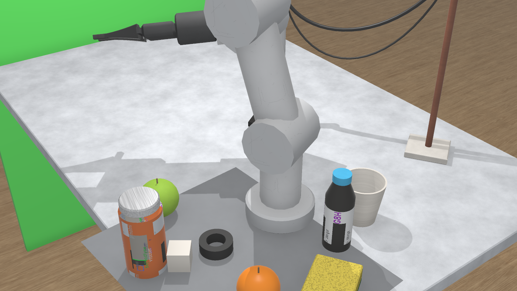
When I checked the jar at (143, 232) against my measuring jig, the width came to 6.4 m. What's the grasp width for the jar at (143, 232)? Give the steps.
6.4 m can't be right, so I'll go by the picture.
Distance ≈ 90.7 cm
Endpoints: (121, 235), (164, 230)
Size in the image = √((164 − 121)² + (235 − 230)²) = 43 px
Focal length ≈ 610 px
Physical size = distance × size in the image ÷ focal length = 90.7 × 43 ÷ 610 = 6.4 cm
